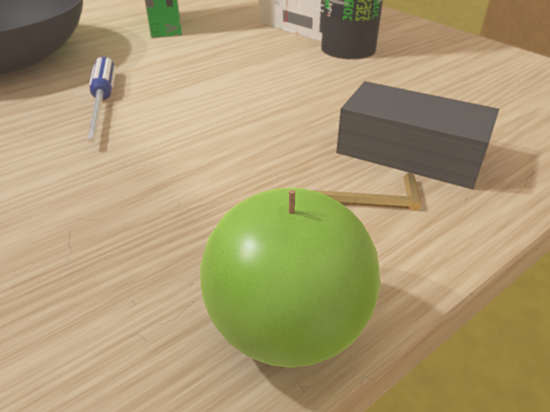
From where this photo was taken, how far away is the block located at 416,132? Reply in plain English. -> The depth of the block located at 416,132 is 31.3 centimeters.
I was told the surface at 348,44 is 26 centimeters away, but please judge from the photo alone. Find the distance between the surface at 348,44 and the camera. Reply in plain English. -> The z-distance from the camera to the surface at 348,44 is 48.3 centimeters.
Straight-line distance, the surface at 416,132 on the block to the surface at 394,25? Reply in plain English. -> Measured point to point, the surface at 416,132 on the block and the surface at 394,25 are 31.9 centimeters apart.
